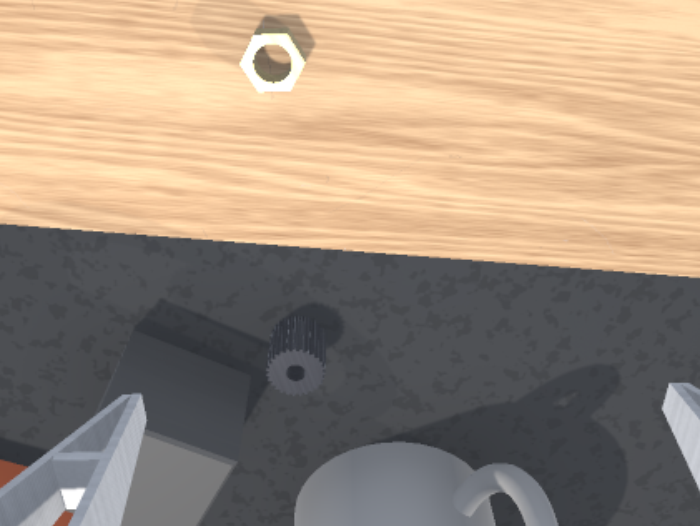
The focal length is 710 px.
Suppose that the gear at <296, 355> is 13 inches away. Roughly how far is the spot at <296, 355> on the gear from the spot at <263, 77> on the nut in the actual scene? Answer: ~4.9 inches.
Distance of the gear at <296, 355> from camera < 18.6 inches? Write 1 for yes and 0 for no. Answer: 1
